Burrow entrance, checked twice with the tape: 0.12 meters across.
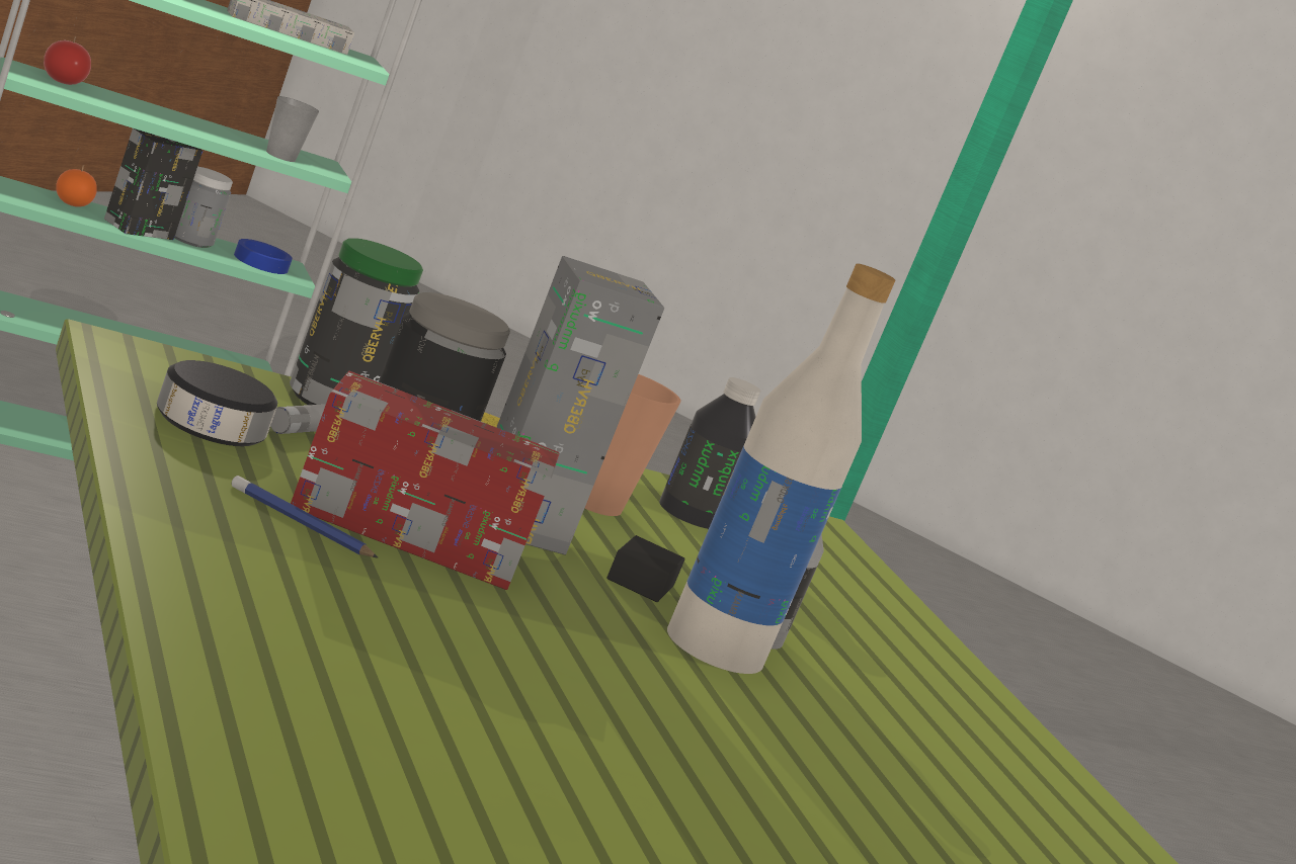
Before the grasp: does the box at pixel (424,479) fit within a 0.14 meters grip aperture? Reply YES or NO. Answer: YES
